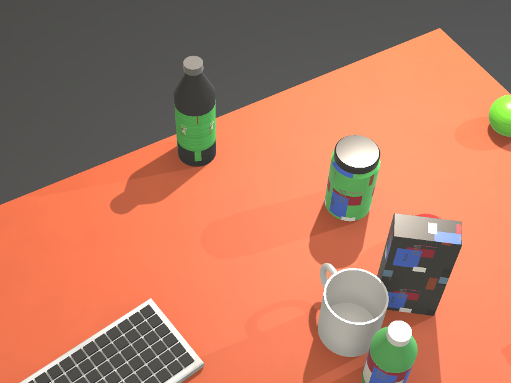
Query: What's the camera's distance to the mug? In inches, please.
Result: 47.2 inches
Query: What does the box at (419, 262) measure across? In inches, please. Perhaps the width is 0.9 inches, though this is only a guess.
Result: 3.7 inches
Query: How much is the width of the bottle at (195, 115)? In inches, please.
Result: 2.5 inches
